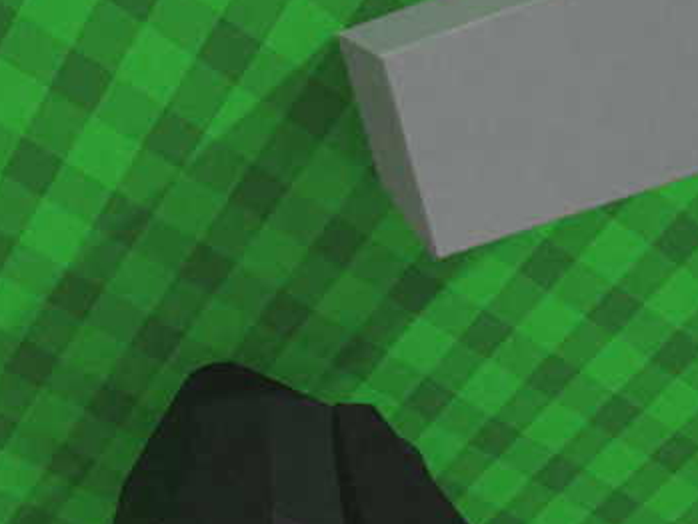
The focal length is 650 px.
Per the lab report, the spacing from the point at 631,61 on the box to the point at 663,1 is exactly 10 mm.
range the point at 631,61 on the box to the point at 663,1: 10 mm.
